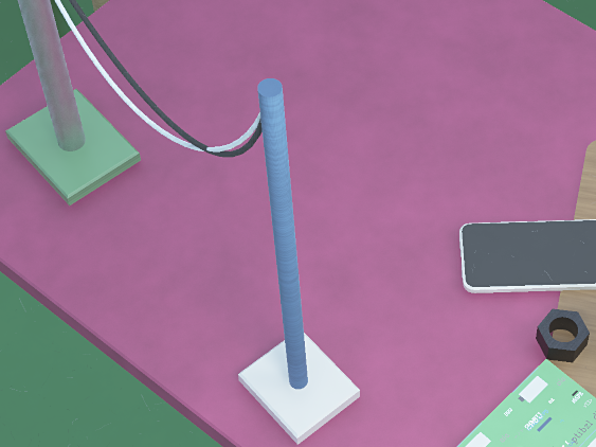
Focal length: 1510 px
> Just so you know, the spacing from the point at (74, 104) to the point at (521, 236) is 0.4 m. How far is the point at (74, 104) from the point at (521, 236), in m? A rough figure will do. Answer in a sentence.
The distance from the point at (74, 104) to the point at (521, 236) is 0.4 m.
